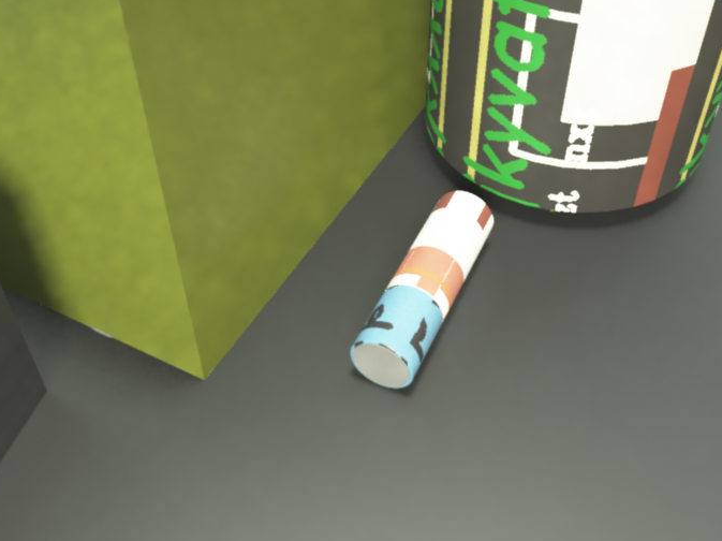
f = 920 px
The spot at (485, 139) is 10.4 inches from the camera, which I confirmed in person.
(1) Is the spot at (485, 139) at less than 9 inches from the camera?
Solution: No.
